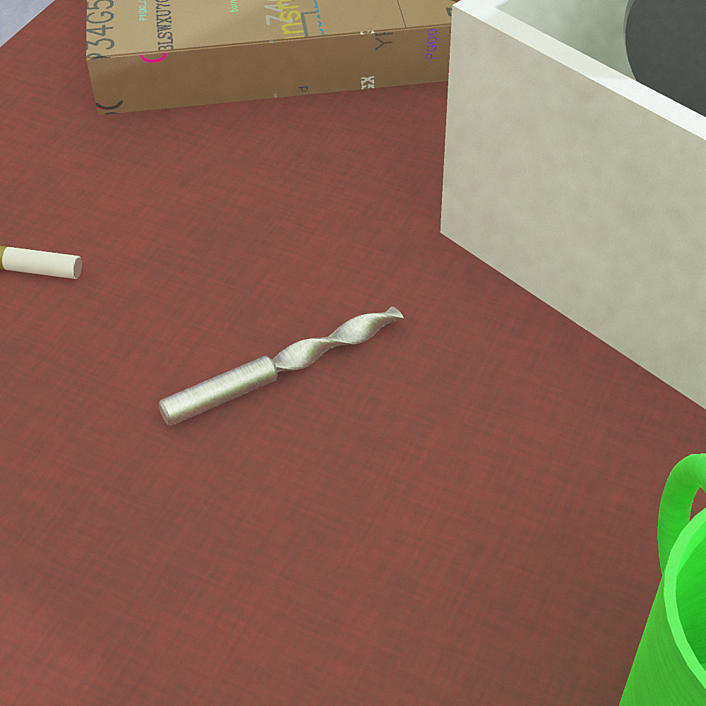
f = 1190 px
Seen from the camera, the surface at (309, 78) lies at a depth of 62 cm.
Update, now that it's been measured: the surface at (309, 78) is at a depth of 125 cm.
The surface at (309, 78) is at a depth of 125 cm.
